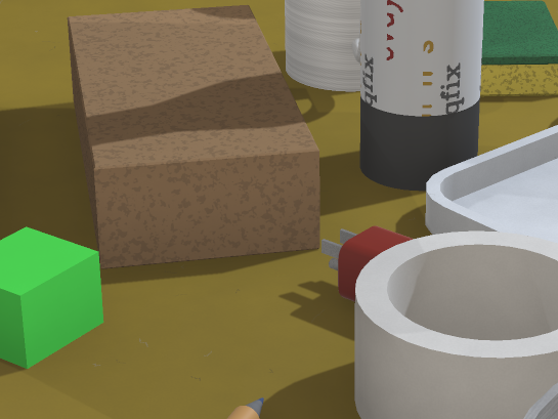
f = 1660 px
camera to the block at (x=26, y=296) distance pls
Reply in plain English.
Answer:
66 cm, roughly.
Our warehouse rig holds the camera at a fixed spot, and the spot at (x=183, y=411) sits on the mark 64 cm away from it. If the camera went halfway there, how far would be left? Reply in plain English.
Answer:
Going by the figure you gave, it's 32 cm.
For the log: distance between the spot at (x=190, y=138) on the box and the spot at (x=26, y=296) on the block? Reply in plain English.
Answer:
Straight line: 13 cm.
